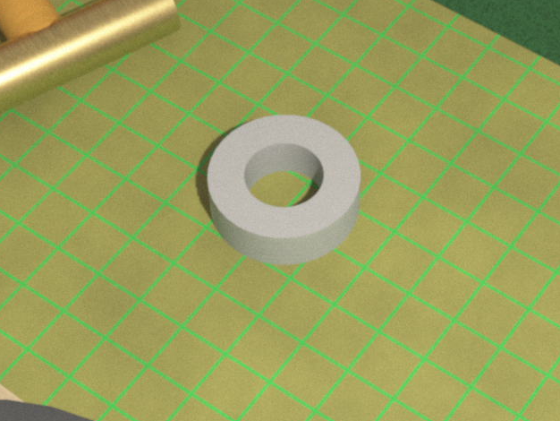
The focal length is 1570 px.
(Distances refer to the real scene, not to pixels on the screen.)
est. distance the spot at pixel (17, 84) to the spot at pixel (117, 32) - 5 centimeters
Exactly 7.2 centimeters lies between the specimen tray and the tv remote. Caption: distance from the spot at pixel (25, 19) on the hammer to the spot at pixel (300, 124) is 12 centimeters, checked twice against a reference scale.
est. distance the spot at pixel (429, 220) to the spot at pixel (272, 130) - 7 centimeters
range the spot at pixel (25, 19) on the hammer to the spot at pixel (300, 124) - 12 centimeters
